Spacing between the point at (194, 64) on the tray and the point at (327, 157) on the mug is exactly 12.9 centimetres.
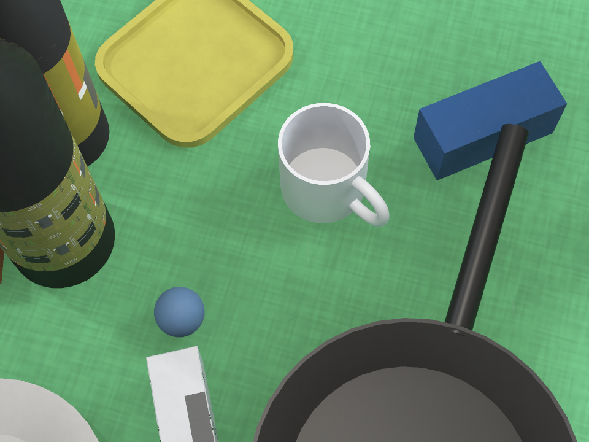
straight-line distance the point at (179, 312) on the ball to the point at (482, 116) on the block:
24.7 centimetres
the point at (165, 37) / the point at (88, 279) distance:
20.2 centimetres
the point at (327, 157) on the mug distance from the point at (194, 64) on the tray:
12.9 centimetres
